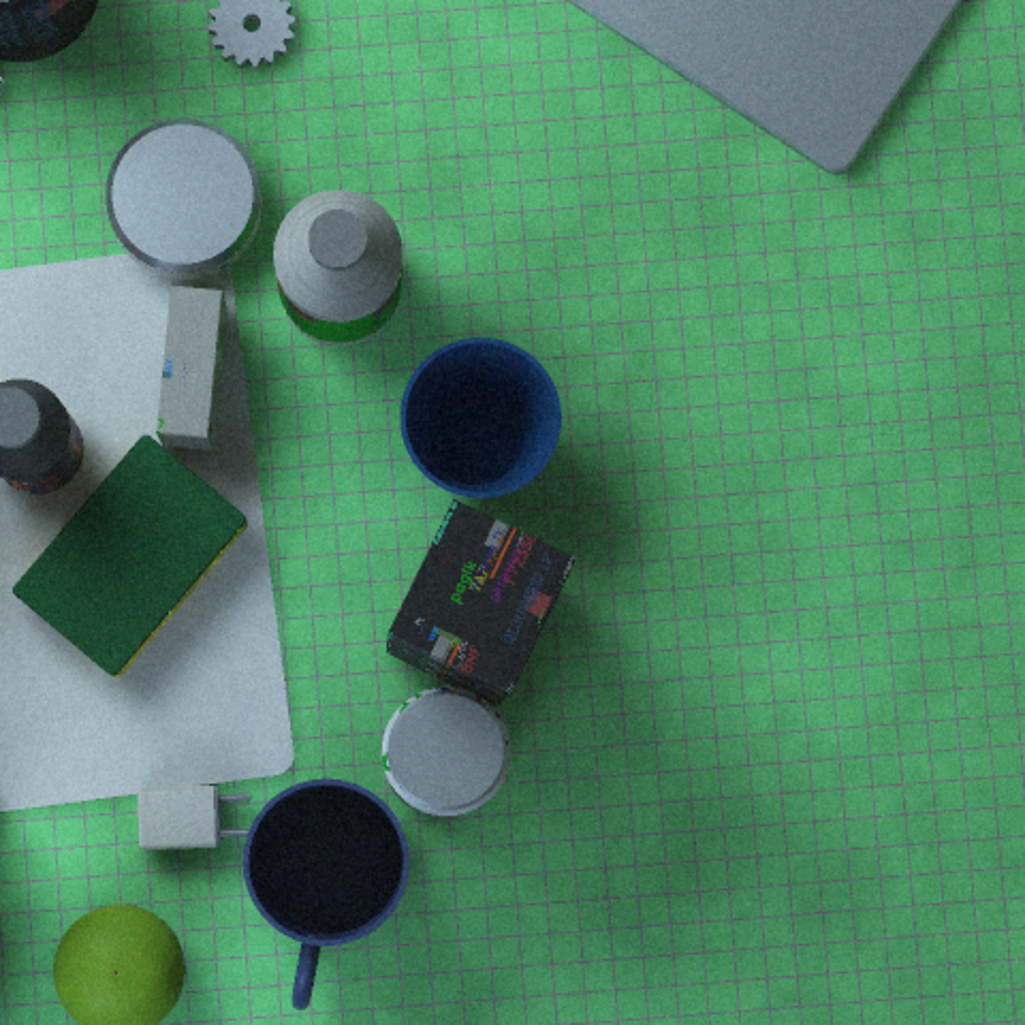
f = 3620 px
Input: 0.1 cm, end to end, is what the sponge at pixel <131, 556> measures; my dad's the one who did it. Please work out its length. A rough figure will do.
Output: 0.1 cm can't be right. It looks like about 0.1 metres.
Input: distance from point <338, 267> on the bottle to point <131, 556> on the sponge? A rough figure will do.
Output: 0.2 metres or so.
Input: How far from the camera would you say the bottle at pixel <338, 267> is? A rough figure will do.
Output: Somewhere near 1.8 metres.
